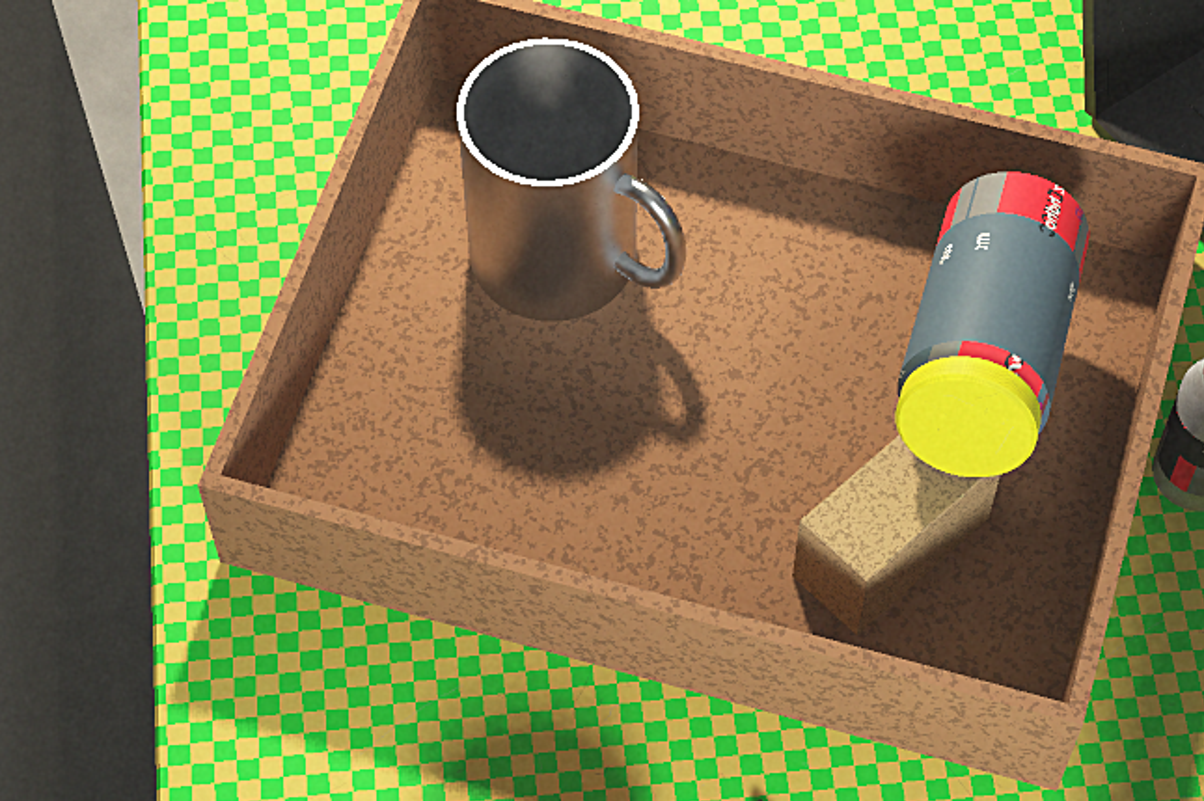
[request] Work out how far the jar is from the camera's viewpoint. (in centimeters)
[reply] 116 cm
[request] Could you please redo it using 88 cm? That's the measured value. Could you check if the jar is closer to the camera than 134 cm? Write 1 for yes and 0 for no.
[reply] 1
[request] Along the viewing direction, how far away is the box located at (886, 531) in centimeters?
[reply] 90 cm
